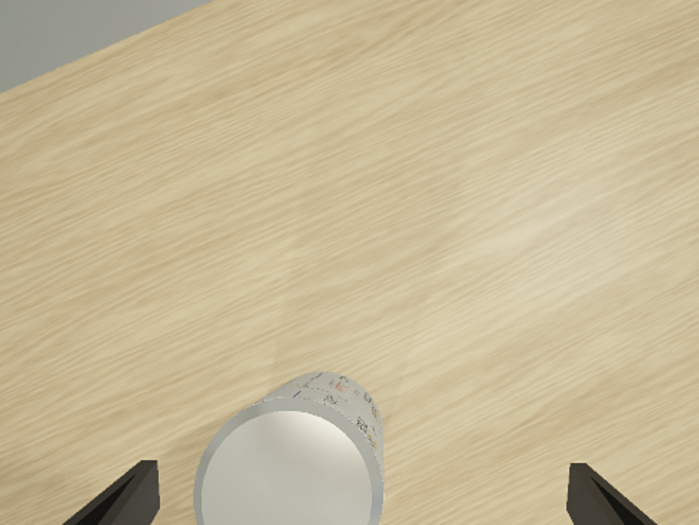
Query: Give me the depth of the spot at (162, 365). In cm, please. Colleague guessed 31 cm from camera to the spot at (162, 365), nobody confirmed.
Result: 33.4 cm
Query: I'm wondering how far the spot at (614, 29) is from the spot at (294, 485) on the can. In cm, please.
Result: 30.3 cm
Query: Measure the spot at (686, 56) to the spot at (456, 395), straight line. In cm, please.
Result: 23.5 cm
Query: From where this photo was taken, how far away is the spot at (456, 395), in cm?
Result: 32.3 cm
